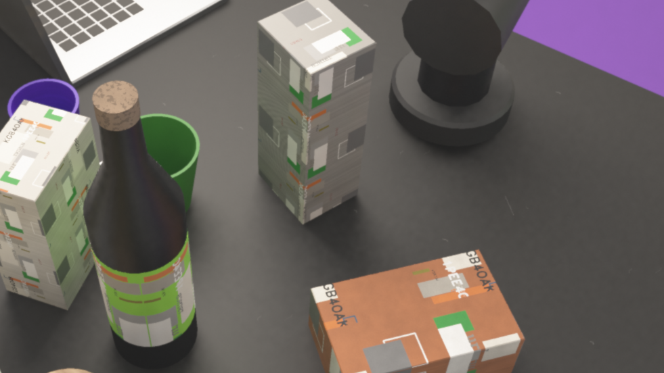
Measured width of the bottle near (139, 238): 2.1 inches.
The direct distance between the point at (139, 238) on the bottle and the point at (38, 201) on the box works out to 3.3 inches.
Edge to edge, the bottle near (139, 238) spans 2.1 inches.
